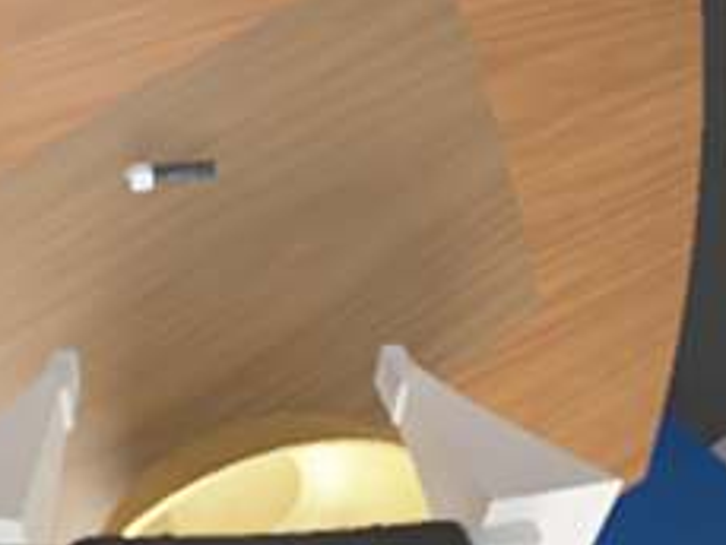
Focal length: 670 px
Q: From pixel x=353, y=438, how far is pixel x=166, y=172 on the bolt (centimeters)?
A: Approx. 12.7 cm
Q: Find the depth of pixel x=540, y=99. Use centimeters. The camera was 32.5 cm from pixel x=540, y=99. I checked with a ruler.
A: 32.5 cm
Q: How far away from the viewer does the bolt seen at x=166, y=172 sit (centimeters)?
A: Approx. 24 cm
